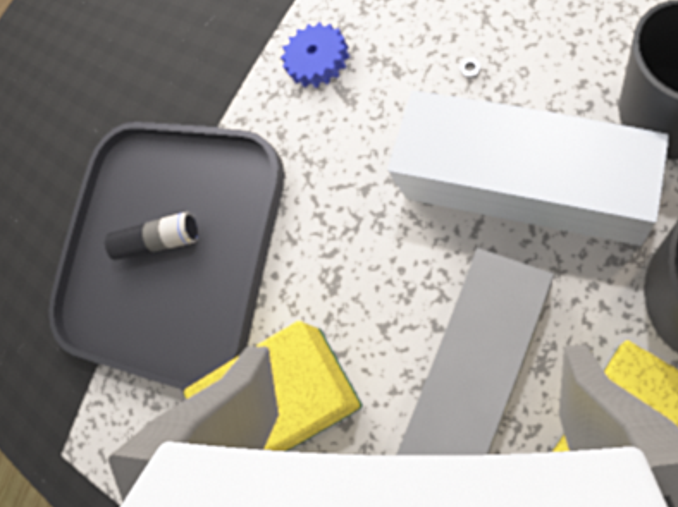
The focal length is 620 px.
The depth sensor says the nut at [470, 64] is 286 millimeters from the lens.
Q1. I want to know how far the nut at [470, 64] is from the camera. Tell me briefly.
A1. 286 millimeters from the camera.

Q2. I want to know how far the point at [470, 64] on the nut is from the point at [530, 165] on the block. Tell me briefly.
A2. 82 millimeters

